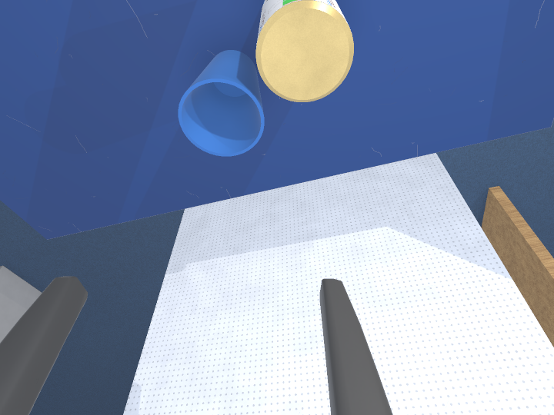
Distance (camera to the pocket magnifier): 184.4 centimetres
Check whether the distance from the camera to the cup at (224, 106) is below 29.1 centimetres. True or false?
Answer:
false
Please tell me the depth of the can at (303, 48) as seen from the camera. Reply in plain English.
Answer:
Around 24.3 centimetres.
